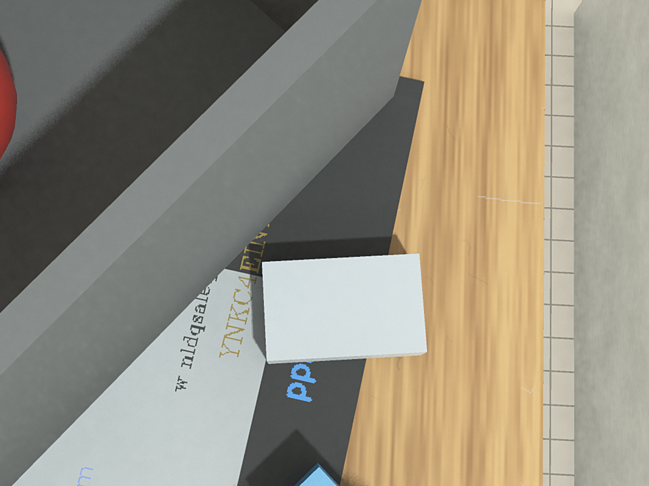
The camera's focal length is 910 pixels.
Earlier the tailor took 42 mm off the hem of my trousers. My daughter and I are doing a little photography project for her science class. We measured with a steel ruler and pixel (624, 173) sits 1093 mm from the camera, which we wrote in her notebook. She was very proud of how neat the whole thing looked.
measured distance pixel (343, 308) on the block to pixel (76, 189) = 124 mm.
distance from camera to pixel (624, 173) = 1093 mm.
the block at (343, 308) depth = 358 mm.
